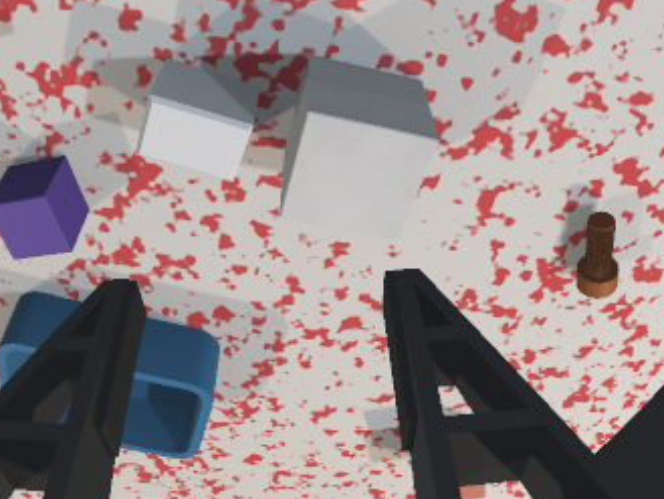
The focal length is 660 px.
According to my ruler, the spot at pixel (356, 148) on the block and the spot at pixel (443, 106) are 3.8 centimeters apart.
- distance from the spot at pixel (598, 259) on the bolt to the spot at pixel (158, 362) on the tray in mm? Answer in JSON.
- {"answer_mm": 140}
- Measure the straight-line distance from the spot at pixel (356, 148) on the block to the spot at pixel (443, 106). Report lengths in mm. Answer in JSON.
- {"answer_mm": 38}
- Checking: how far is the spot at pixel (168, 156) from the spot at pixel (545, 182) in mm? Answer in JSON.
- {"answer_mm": 105}
